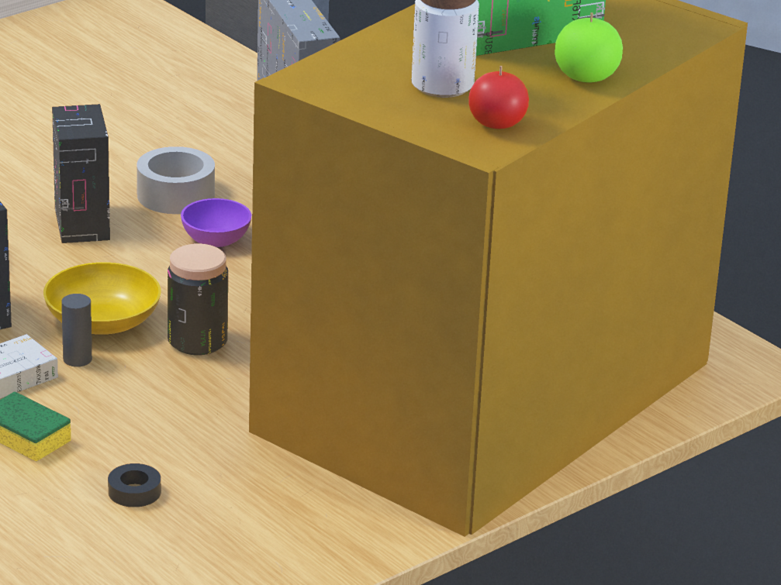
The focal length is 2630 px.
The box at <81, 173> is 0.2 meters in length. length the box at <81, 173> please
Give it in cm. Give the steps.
Actual span = 20.0 cm (given)
Answer: 20.0 cm
